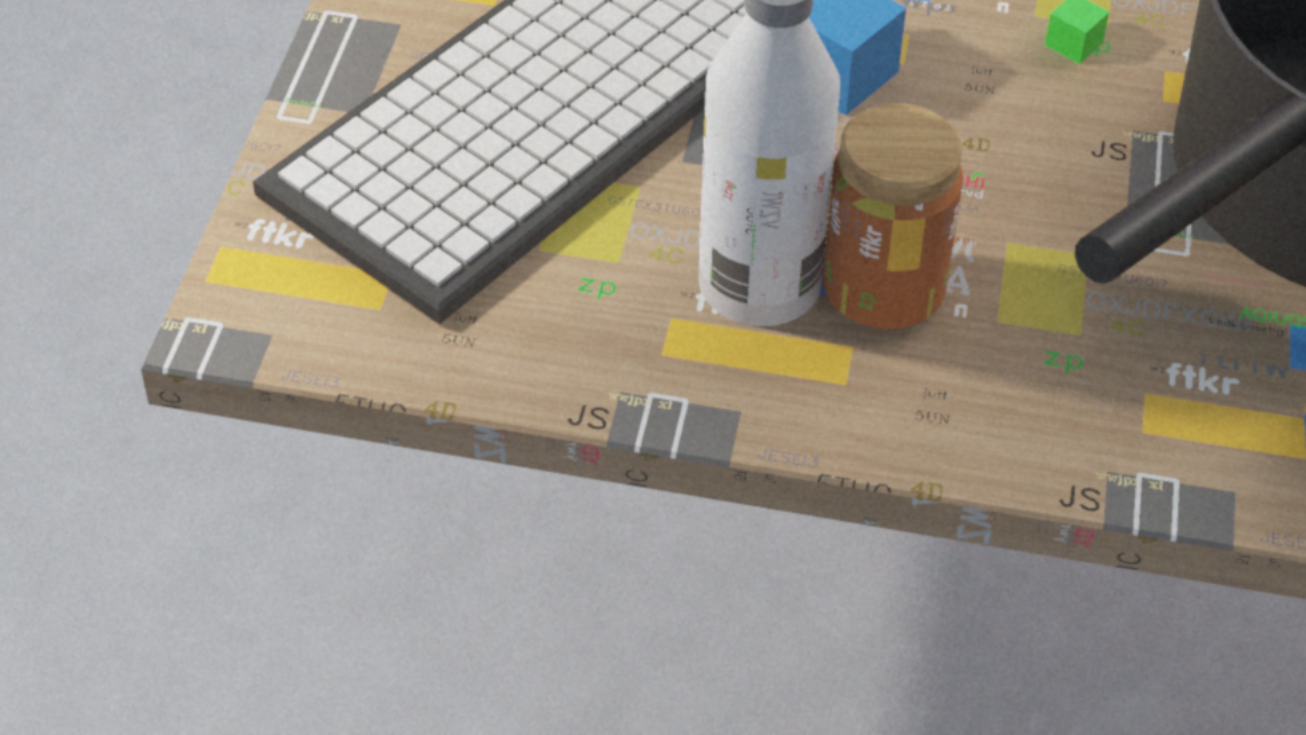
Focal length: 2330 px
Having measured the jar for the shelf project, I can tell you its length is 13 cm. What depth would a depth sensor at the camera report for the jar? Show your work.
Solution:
Physical size ≈ 13.0 cm (as stated)
Endpoints: (876, 326), (907, 105)
Size in the image = √((907 − 876)² + (326 − 105)²) = 223 px
Depth = focal length × physical size / size in the image = 2330 × 13.0 / 223 = 135.8 cm
